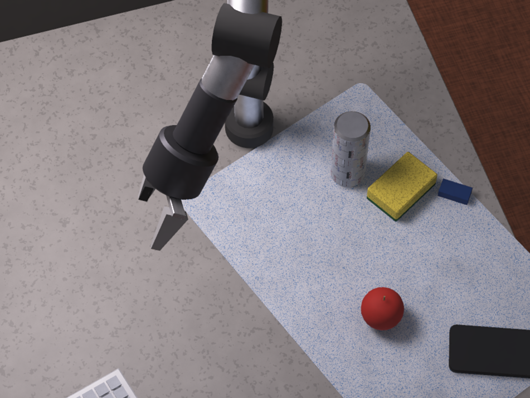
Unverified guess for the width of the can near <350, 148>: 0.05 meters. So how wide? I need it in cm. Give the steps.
Distance from the camera ~ 195.9 cm
Edges: (332, 147), (367, 150)
Apparent size = sqrt((367 - 332)**2 + (150 - 147)**2) = 35 px
Focal length ~ 1340 px
Physical size = distance from the camera * apparent size / focal length = 195.9 * 35 / 1340 = 5.1 cm
